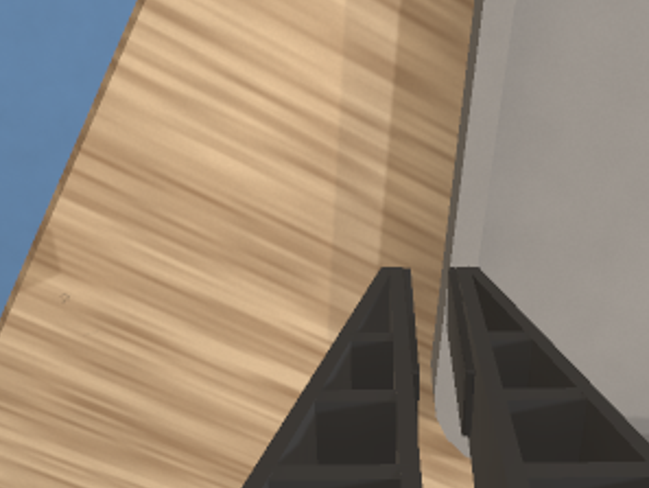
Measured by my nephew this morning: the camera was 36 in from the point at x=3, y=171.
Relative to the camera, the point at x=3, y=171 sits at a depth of 36 in.
